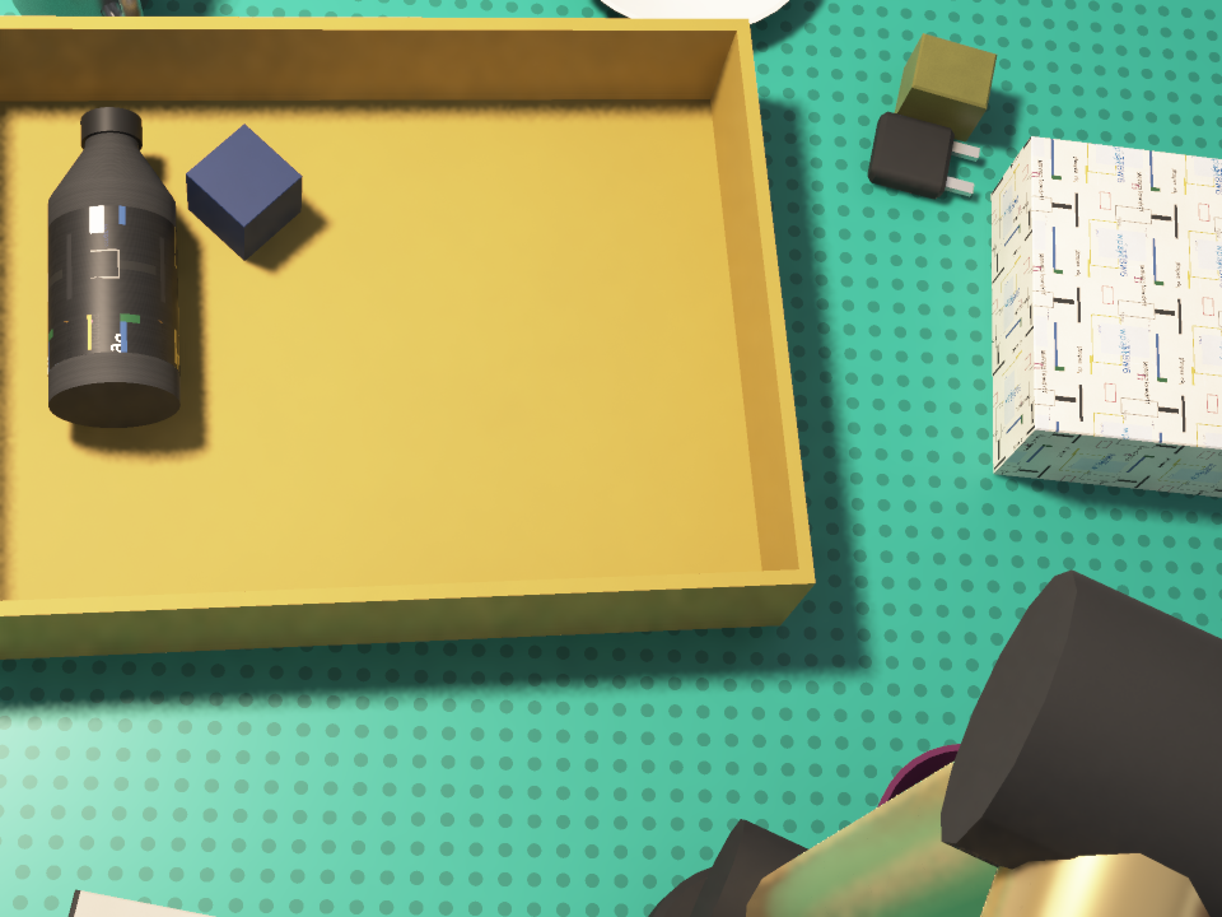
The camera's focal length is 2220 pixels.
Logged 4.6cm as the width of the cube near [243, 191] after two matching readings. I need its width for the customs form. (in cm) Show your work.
Physical size = 4.6 cm, as given
No estimate is needed, so the answer is 4.6 cm.
